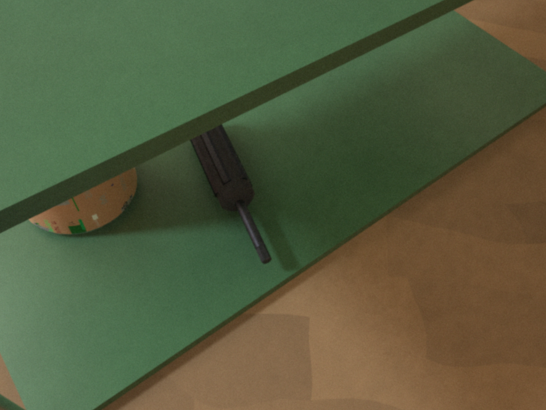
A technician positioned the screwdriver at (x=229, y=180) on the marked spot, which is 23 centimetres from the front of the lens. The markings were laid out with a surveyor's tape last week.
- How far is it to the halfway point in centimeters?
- That comes to 11.5 centimetres.
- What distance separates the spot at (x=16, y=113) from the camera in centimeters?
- That's 10.7 centimetres.
